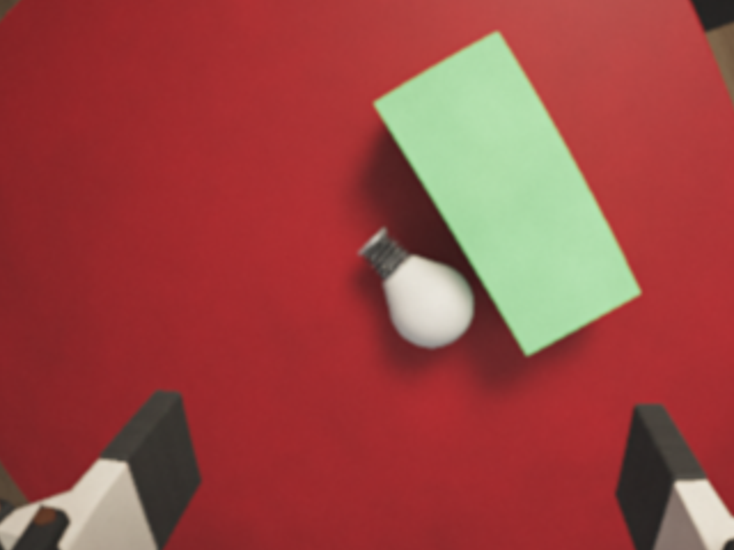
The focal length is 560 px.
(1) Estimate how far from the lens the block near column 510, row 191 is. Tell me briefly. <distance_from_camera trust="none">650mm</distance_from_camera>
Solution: About 200mm.
